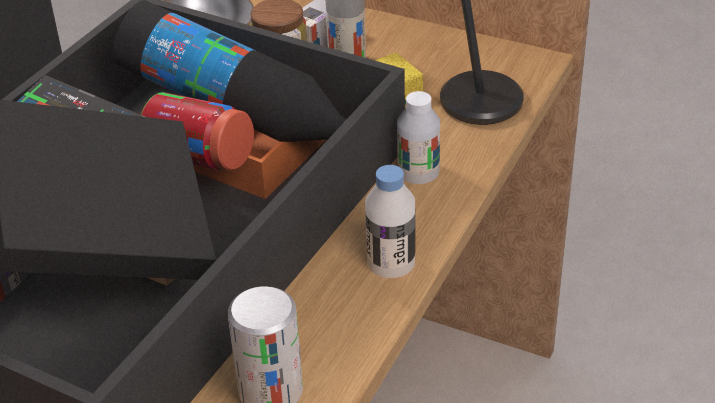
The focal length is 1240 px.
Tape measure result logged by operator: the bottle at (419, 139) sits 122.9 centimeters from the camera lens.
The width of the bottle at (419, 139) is 4.2 centimeters.
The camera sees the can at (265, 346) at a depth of 98.1 centimeters.
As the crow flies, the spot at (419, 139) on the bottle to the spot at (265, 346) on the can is 33.2 centimeters.
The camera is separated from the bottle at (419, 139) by 122.9 centimeters.
